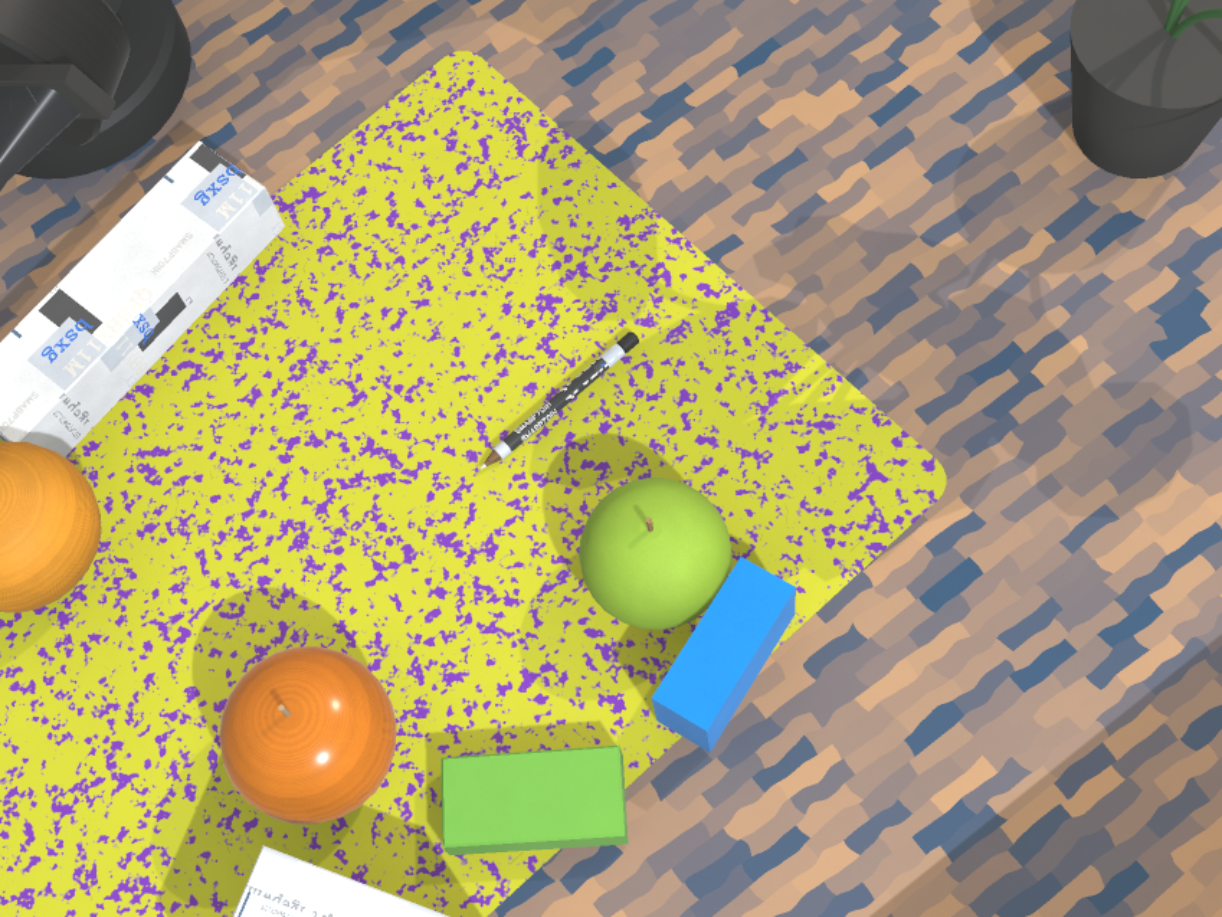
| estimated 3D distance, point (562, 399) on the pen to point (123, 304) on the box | 21.6cm |
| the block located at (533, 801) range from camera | 72.2cm |
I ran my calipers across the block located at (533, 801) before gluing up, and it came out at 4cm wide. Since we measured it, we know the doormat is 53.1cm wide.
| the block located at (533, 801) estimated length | 7.7cm |
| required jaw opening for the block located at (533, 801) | 4cm |
